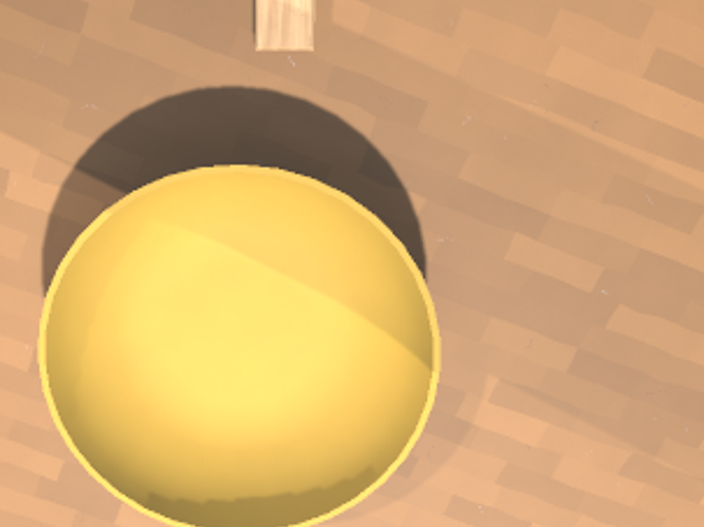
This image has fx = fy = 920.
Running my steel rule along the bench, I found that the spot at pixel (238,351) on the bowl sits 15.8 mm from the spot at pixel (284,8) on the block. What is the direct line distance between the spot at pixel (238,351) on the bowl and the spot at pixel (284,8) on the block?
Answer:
That 15.8 mm doesn't fit this picture. I'd estimate 15.8 centimetres.
